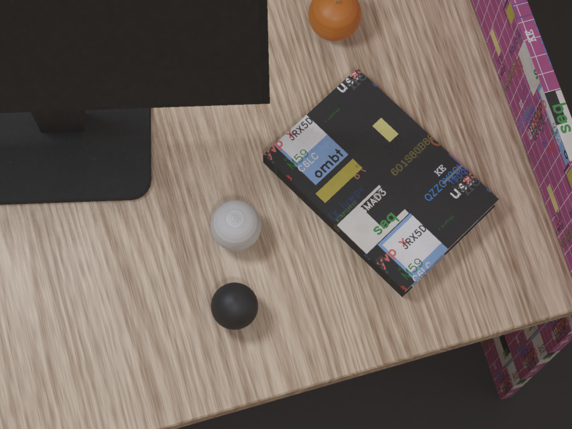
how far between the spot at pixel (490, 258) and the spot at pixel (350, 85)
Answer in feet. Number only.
0.9

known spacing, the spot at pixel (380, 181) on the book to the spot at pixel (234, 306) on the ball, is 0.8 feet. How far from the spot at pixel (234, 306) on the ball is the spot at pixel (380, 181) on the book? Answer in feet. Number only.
0.8

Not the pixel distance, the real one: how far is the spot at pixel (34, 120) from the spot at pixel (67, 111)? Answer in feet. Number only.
0.3

